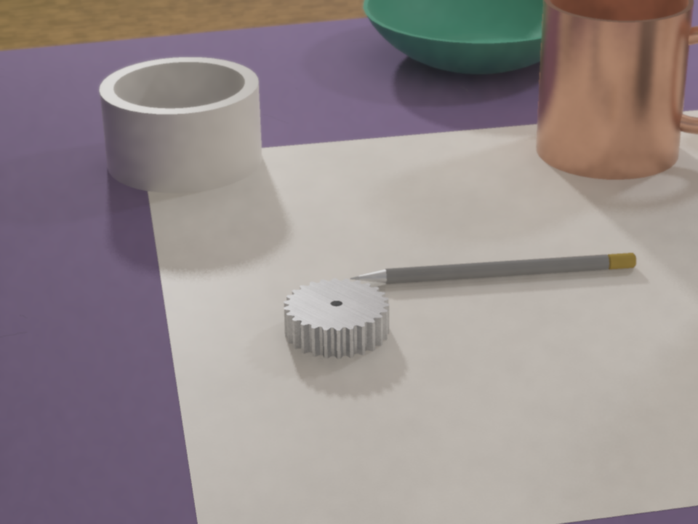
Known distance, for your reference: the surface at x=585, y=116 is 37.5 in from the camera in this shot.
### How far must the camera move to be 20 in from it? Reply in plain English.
It works out to 17.5 in.

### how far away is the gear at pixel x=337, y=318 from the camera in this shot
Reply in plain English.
In camera coordinates, the gear at pixel x=337, y=318 has a depth of 30.4 in.

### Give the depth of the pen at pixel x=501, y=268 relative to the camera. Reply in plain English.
Relative to the camera, the pen at pixel x=501, y=268 sits at a depth of 33.2 in.

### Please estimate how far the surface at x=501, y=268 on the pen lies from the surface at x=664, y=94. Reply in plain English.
The segment joining the surface at x=501, y=268 on the pen and the surface at x=664, y=94 has a length of 7.7 in.

